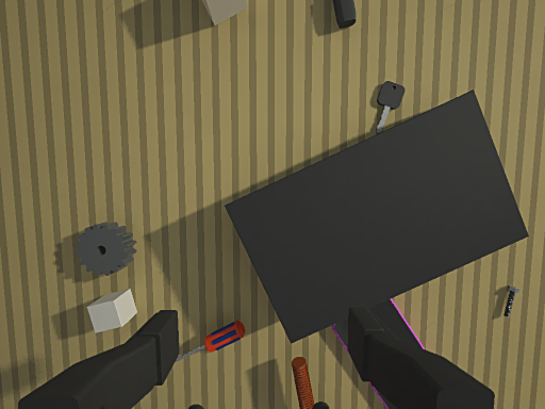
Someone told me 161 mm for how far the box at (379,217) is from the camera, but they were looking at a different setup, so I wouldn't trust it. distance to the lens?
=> 209 mm
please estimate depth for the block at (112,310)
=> 228 mm
